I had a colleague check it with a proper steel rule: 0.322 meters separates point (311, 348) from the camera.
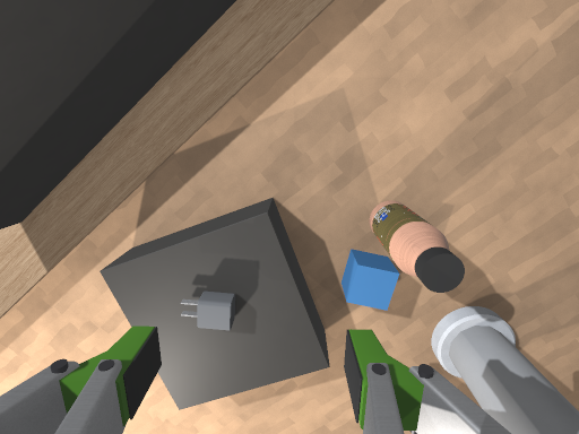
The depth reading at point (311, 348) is 0.322 meters.
